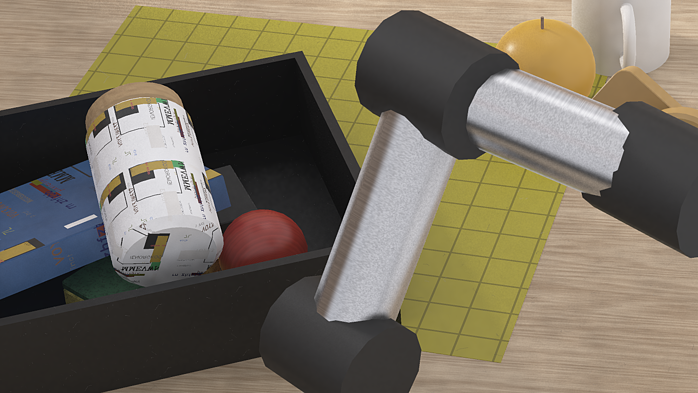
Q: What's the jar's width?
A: 0.08 meters
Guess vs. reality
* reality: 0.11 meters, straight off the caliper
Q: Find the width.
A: 0.11 meters
